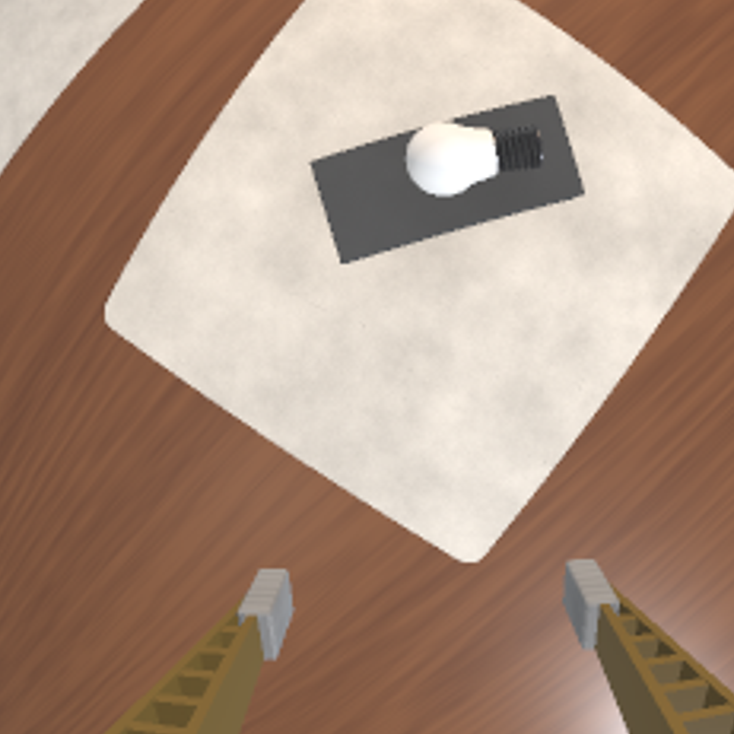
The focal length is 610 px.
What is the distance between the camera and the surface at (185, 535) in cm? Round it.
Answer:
Somewhere near 44 cm.
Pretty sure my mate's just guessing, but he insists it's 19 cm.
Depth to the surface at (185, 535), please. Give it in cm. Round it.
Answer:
Roughly 44 cm from the viewpoint.
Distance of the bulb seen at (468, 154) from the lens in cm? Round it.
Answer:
About 30 cm.
